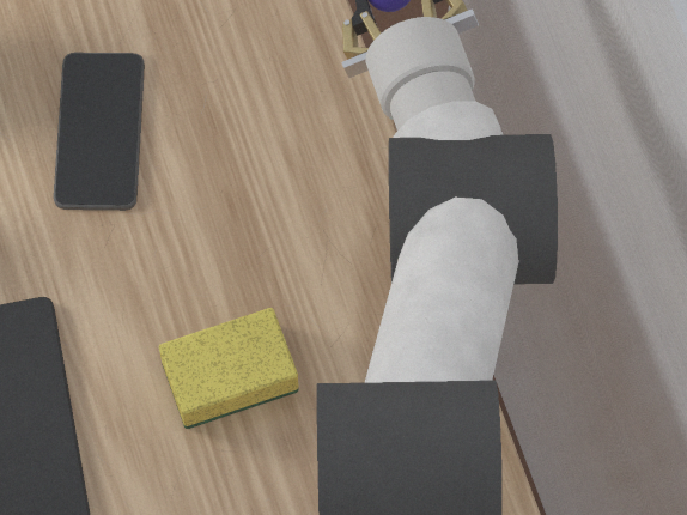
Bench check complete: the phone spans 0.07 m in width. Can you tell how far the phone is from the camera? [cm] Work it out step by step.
Real size ~ 7.0 cm, as given
Edges: (58, 128), (141, 133)
Size in the image = sqrt((141 - 58)**2 + (133 - 128)**2) = 83 px
Focal length ~ 2750 px
Distance from the camera = focal length * real size / size in the image = 2750 * 7.0 / 83 = 231.9 cm
